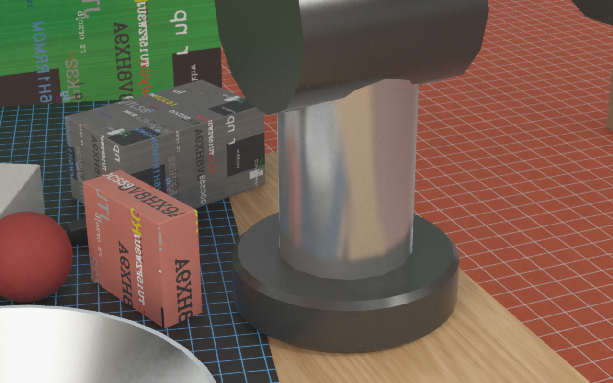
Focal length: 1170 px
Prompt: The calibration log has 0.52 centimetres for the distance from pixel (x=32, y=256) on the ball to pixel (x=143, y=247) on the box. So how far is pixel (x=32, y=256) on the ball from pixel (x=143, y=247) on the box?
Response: I think there's been a mix-up: it looks like 6.9 centimetres, not 0.52 centimetres.

